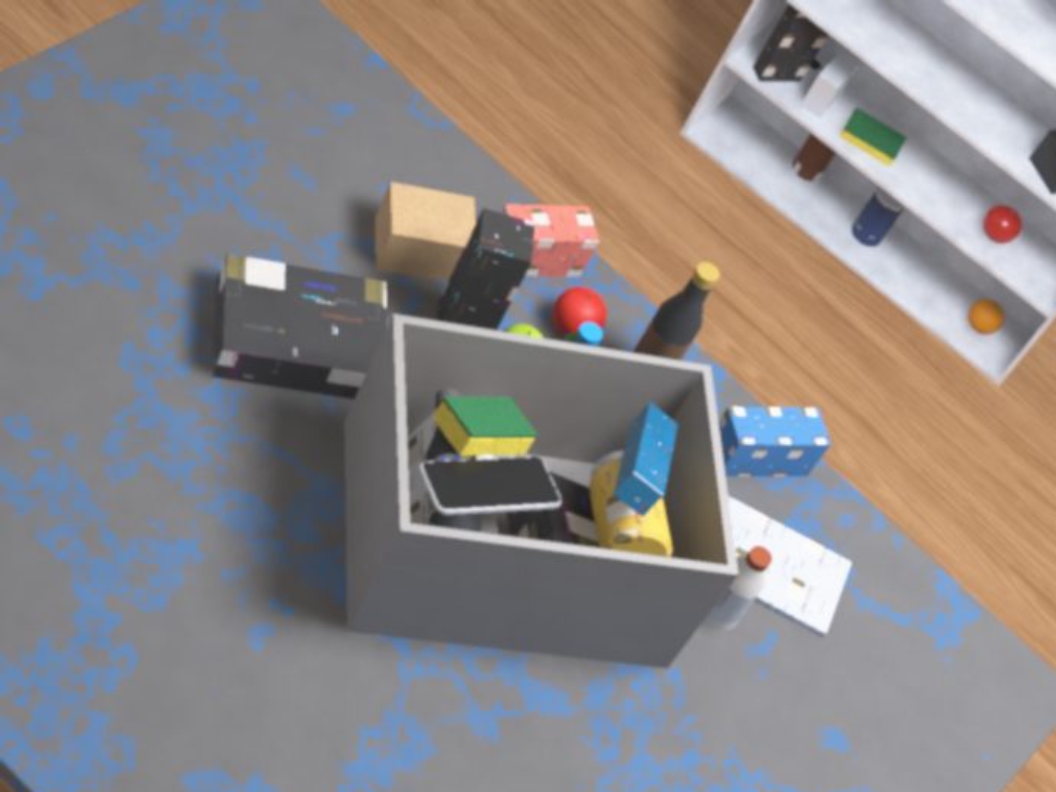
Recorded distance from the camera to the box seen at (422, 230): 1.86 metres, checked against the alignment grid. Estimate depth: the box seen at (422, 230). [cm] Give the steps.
Distance from the camera ≈ 186.0 cm, as given
So the depth is 186.0 cm.
